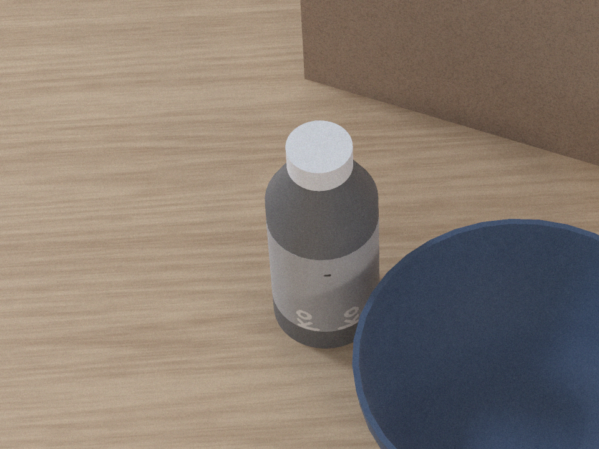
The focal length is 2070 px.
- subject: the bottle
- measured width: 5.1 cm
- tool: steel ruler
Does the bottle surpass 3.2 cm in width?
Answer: Yep
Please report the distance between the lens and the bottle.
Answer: 93.8 cm
